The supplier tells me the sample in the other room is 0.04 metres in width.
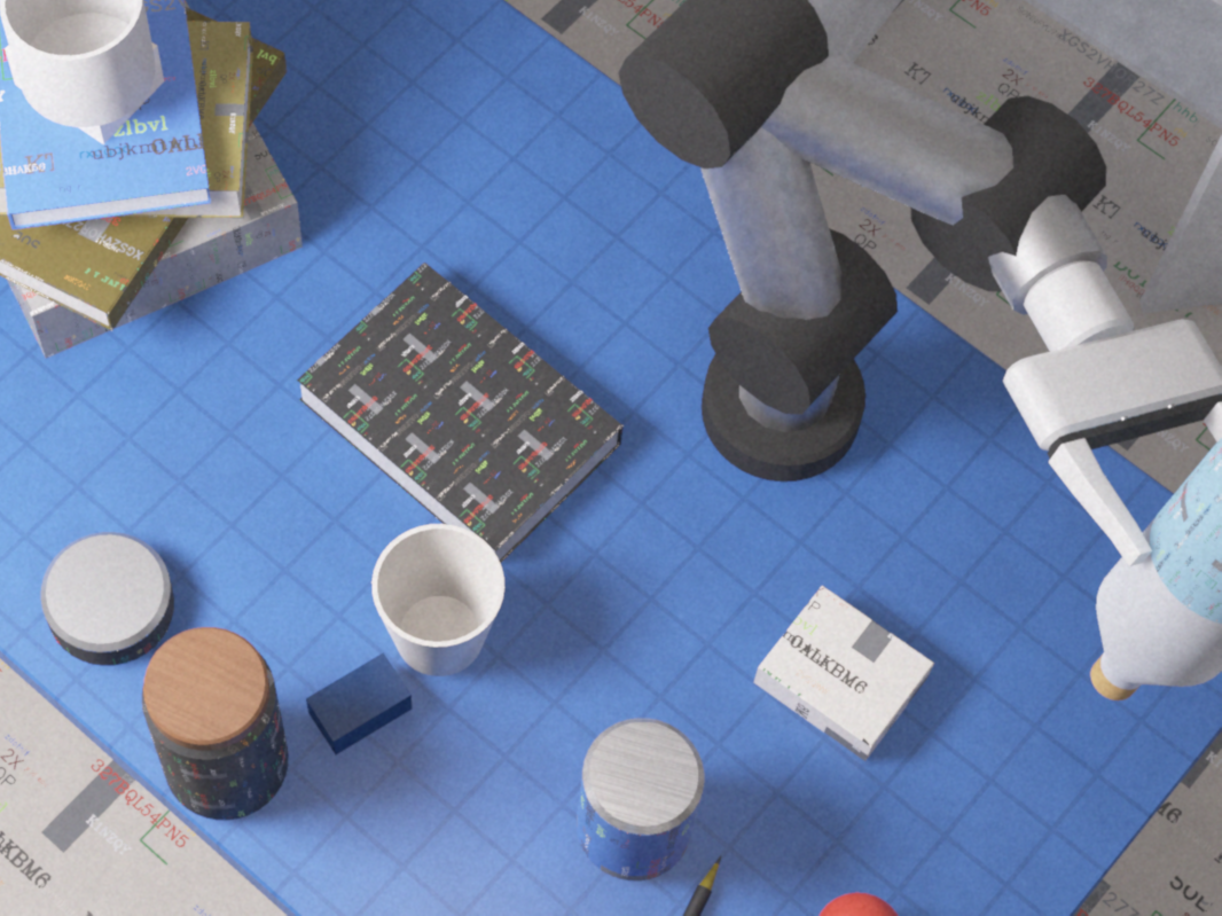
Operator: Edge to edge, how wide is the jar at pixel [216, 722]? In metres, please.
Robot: About 0.08 metres
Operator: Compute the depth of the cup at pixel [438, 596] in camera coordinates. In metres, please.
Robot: About 1.73 metres
